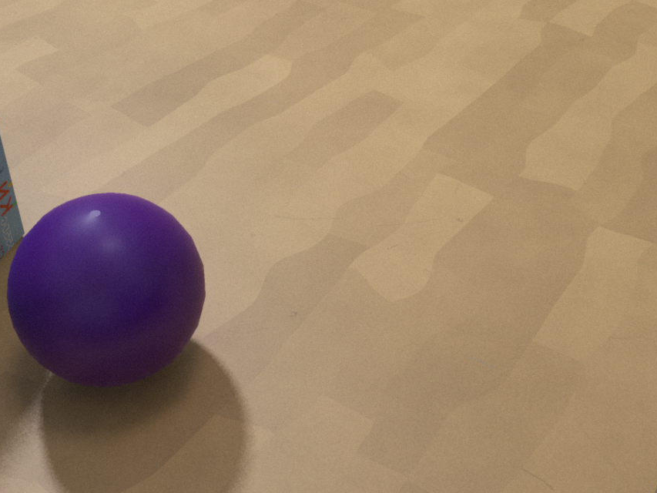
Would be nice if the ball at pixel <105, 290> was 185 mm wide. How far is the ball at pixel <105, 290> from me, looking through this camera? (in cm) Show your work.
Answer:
Real size ≈ 4.7 cm
Edge pixels: (7, 289), (205, 289)
Size in pixels = 205 - 7 = 198 px
Focal length ≈ 880 px
Distance = focal length × real size / size in pixels = 880 × 4.7 / 198 = 20.9 cm
